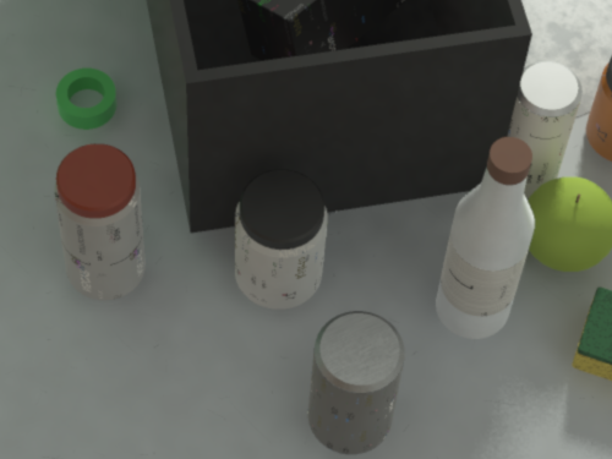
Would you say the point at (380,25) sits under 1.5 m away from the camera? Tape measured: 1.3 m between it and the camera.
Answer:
Yes
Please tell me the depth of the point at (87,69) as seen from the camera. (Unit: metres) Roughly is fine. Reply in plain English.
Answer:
Depth: 1.3 m.
